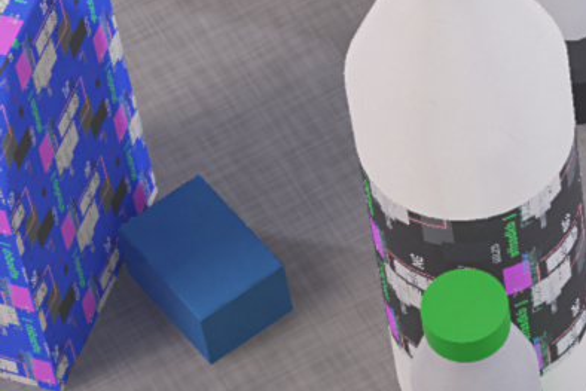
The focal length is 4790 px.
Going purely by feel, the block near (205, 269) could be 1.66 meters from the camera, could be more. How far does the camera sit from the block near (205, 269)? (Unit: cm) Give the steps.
Real span ≈ 6.2 cm
Opposite edges: (149, 206), (260, 330)
Span in the image = √((260 - 149)² + (330 - 206)²) = 166 px
Distance from the camera = focal length × real span / span in the image = 4790 × 6.2 / 166 = 178.9 cm
